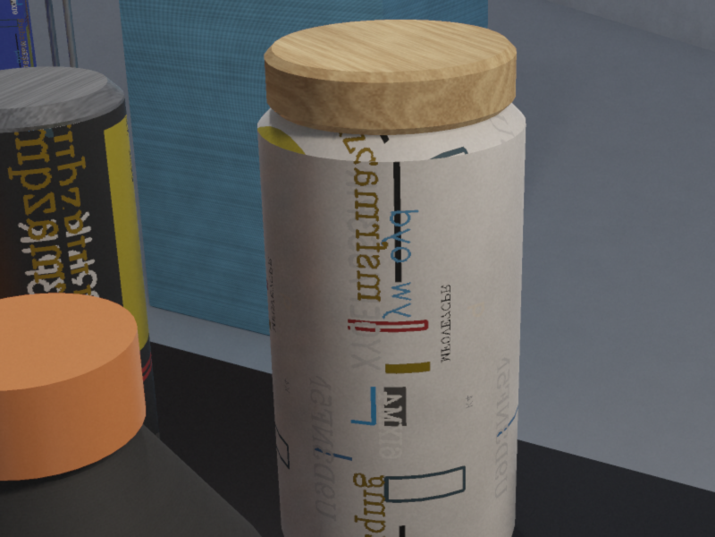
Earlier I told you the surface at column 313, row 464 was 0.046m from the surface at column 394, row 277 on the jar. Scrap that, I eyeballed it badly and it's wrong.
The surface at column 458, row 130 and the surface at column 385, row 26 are 0.052m apart.
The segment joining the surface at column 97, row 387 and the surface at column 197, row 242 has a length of 1.862m.
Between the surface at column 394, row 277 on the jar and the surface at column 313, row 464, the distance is 0.062m.
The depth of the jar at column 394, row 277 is 0.295m.
